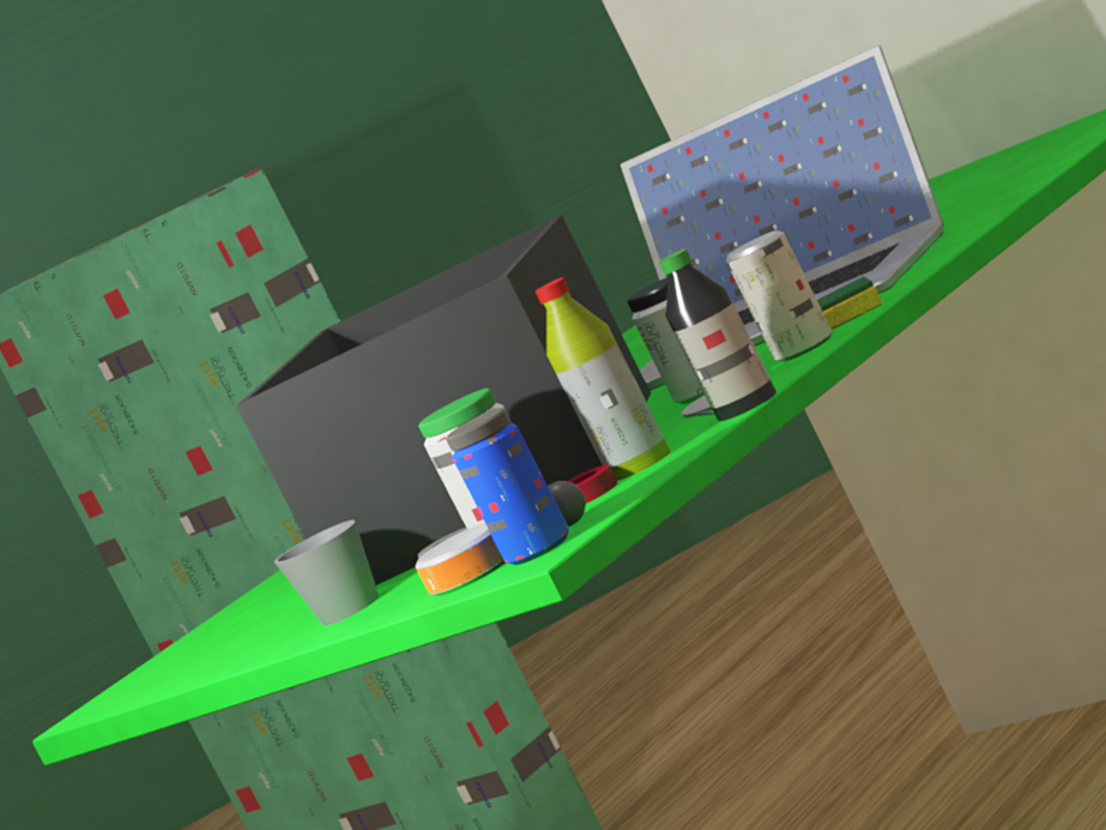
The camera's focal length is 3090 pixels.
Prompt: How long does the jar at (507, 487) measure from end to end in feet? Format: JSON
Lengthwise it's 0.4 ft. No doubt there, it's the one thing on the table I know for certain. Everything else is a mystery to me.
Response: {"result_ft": 0.4}

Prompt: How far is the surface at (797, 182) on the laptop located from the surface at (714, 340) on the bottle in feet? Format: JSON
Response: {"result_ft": 1.9}

